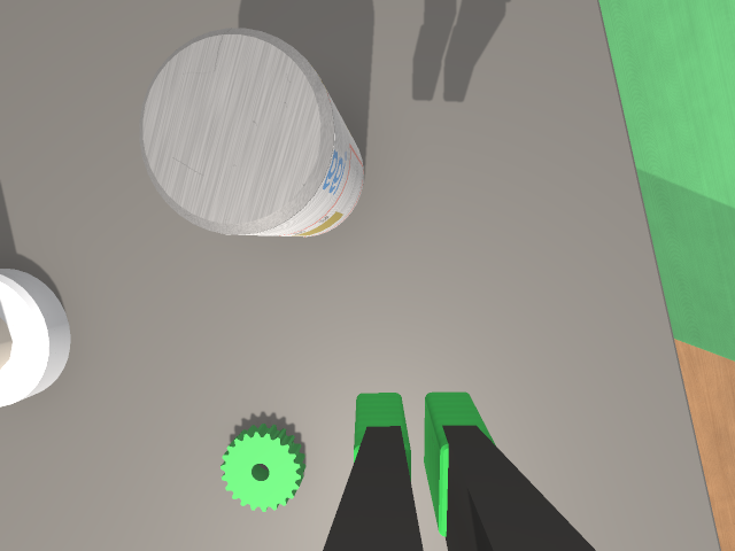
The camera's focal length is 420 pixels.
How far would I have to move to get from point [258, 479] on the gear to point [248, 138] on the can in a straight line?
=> 21.5 cm
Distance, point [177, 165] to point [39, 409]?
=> 24.7 cm
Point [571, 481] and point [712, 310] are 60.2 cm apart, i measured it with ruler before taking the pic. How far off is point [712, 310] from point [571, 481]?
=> 60.2 cm
